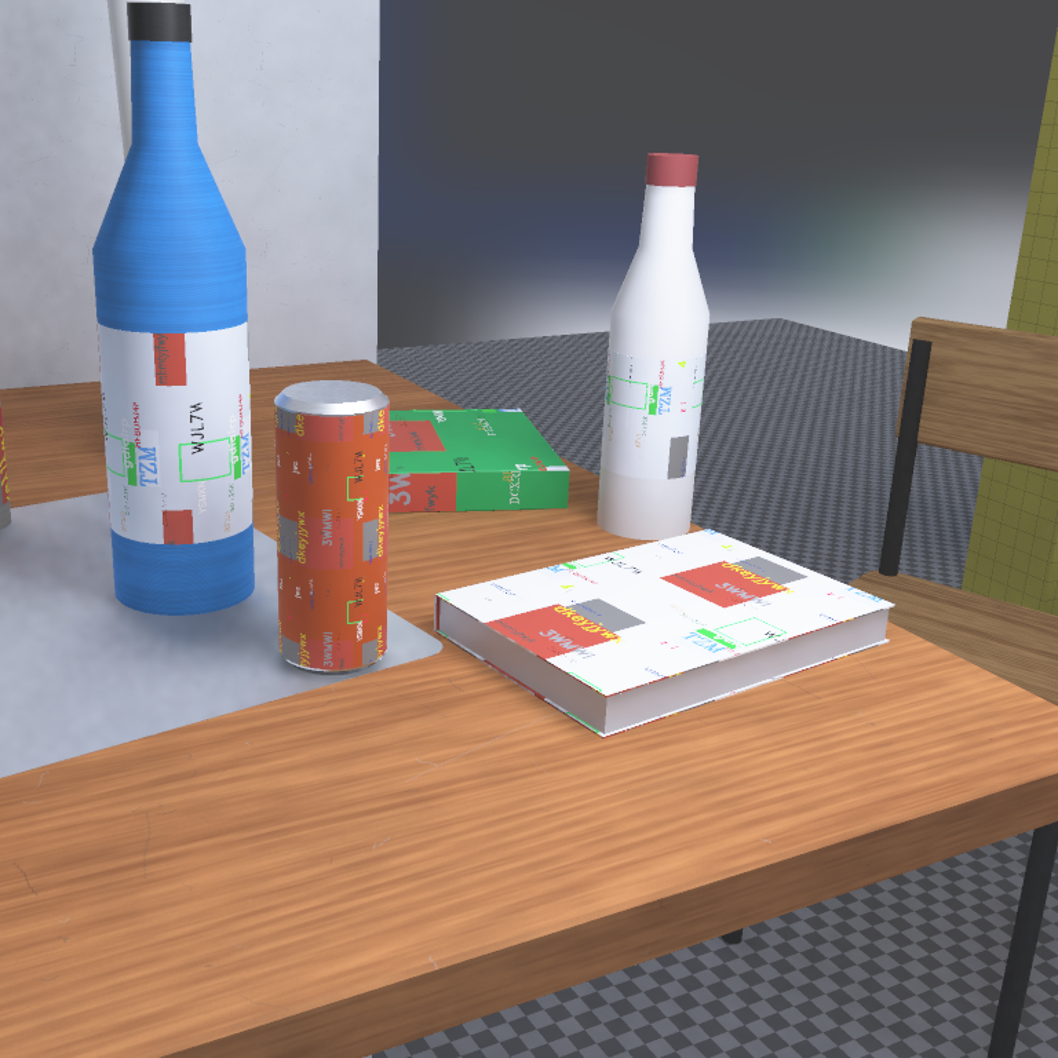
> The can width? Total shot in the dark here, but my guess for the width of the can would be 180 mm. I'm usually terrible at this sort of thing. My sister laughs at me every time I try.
51 mm
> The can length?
139 mm
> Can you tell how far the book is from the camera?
636 mm
